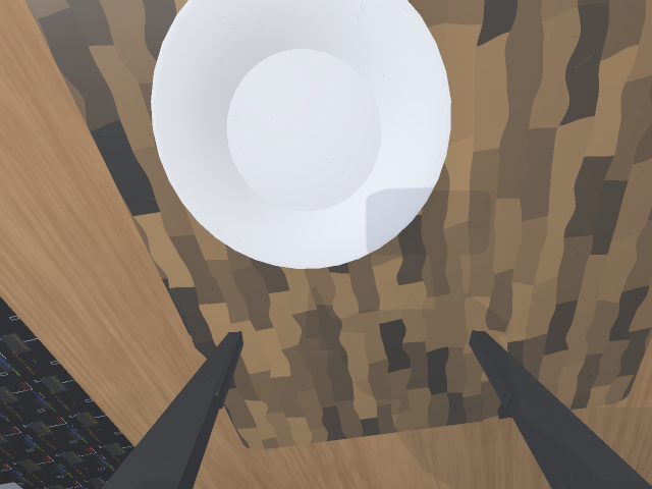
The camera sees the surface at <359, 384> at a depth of 28 centimeters.
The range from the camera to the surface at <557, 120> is 18 centimeters.
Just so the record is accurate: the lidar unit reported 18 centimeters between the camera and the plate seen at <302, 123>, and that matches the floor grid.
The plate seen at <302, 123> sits 18 centimeters from the camera.
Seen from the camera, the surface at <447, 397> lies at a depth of 30 centimeters.
